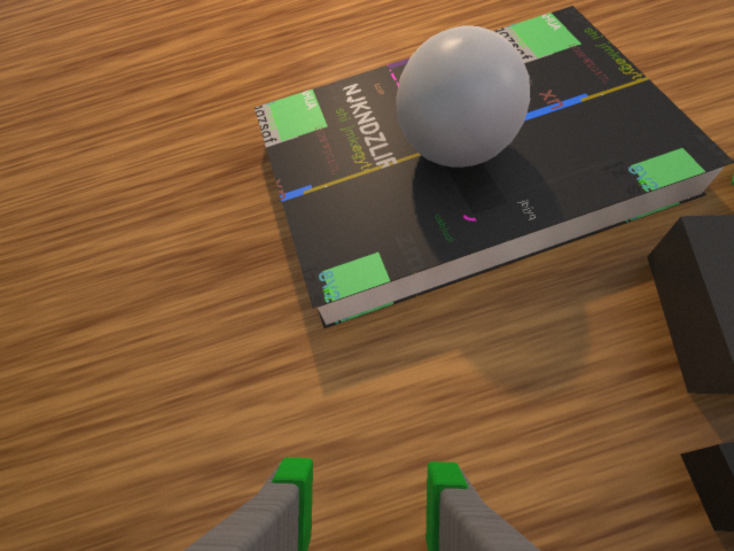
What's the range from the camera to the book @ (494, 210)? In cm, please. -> Roughly 23.3 cm.
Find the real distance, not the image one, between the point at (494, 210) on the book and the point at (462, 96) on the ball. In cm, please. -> Around 6.3 cm.
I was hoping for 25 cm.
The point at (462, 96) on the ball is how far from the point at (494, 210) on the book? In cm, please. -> 6.3 cm
